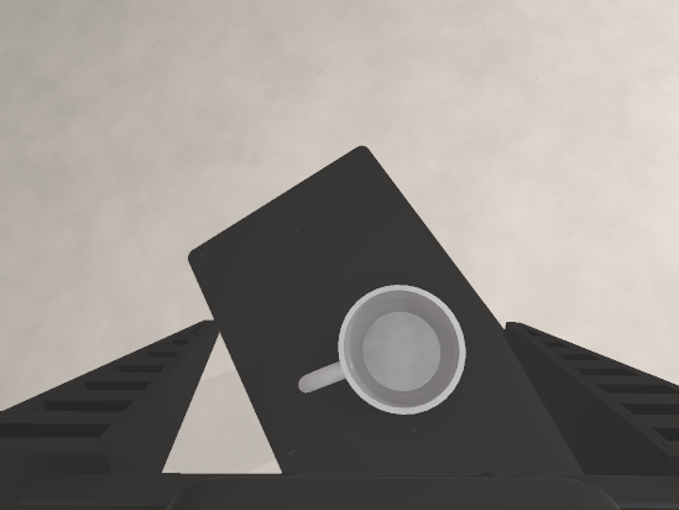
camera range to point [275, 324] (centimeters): 30
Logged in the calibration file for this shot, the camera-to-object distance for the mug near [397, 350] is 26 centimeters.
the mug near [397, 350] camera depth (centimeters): 26
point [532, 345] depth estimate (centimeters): 10
